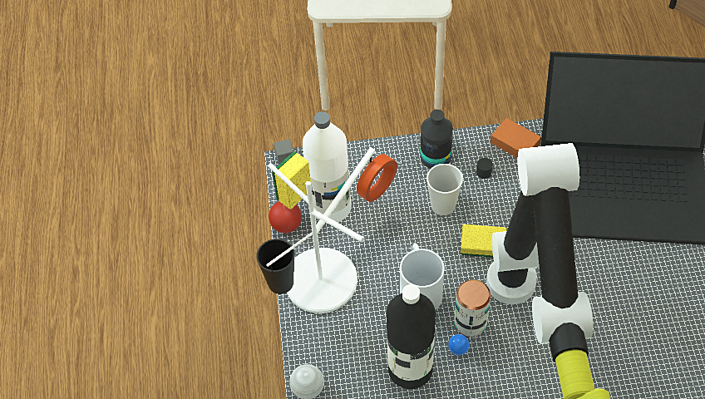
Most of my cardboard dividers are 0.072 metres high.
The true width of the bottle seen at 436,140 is 0.07 metres.
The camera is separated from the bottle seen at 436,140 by 2.3 metres.
